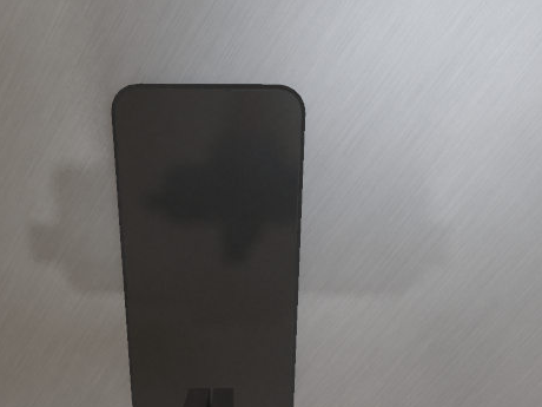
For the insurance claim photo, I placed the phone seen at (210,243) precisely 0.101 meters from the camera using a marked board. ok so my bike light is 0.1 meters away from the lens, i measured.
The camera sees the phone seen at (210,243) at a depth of 0.101 meters.
